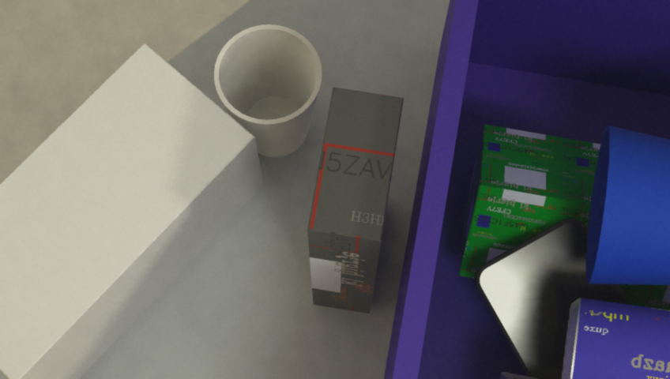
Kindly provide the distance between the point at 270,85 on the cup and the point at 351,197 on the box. The straight-line distance between the point at 270,85 on the cup and the point at 351,197 on the box is 0.225 meters.
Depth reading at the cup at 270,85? The distance from the camera to the cup at 270,85 is 0.8 meters.
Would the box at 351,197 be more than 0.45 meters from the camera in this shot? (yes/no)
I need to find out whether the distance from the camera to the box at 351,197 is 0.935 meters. Yes
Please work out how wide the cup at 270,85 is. The true width of the cup at 270,85 is 0.068 meters.
